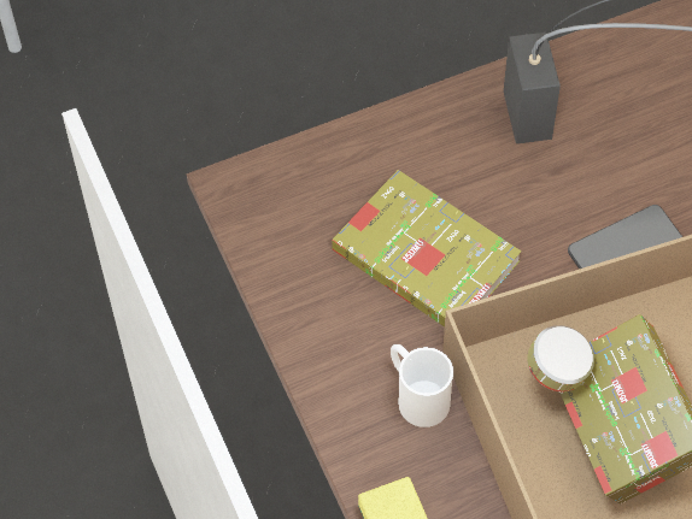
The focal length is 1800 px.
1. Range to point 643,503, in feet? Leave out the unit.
7.9
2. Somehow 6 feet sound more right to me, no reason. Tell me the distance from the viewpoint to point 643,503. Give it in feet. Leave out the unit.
7.9
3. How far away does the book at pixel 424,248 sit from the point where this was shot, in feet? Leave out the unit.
8.4
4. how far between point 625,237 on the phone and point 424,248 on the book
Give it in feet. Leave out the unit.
1
